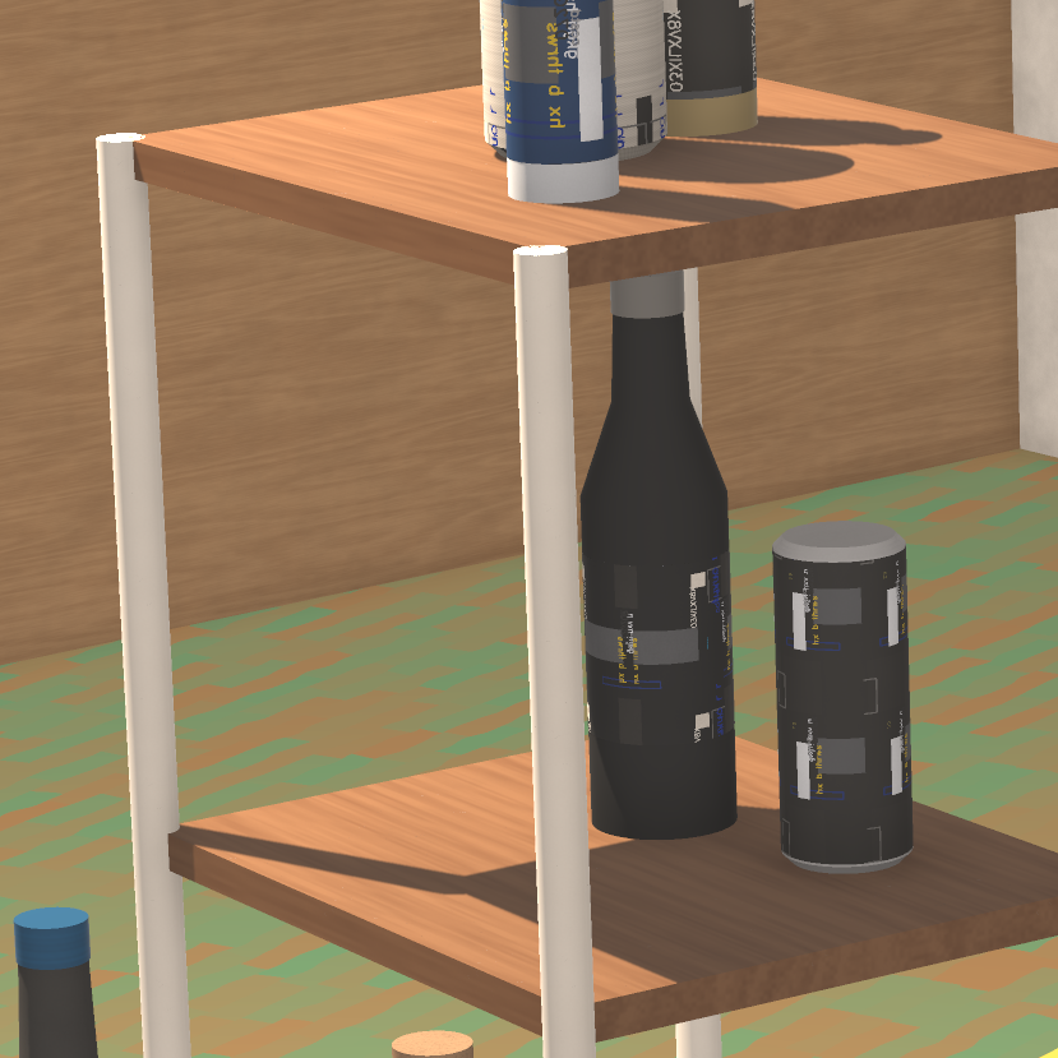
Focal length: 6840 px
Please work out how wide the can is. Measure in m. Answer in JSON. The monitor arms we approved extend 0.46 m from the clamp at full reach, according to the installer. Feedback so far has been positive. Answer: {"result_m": 0.05}
